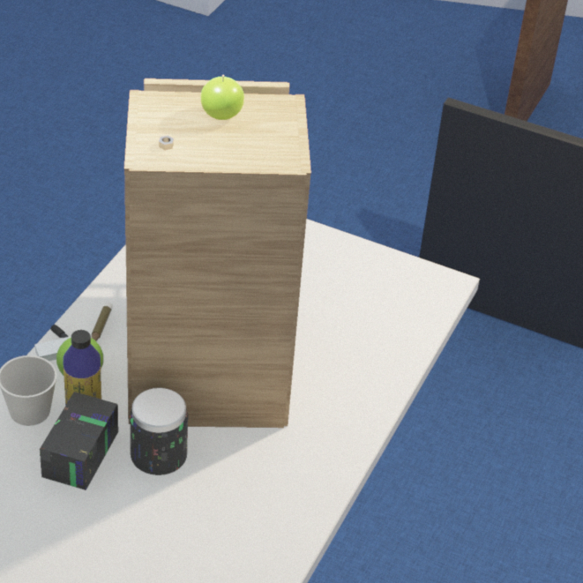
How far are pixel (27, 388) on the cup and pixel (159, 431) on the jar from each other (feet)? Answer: 0.9 feet
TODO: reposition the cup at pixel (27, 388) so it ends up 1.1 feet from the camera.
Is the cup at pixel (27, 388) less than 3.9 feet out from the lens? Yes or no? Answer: No
